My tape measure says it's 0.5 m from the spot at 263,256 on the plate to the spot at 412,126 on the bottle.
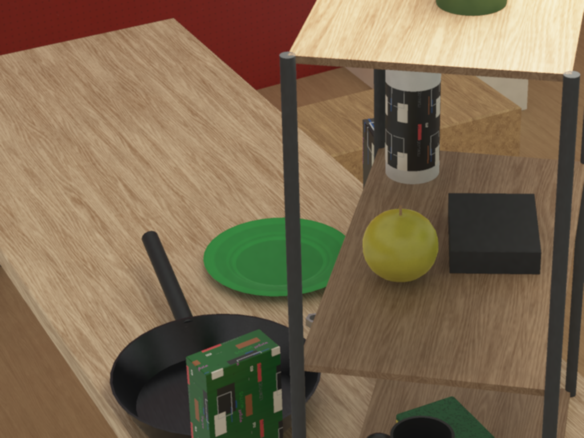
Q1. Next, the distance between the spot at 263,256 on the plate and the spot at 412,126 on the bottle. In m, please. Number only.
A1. 0.5

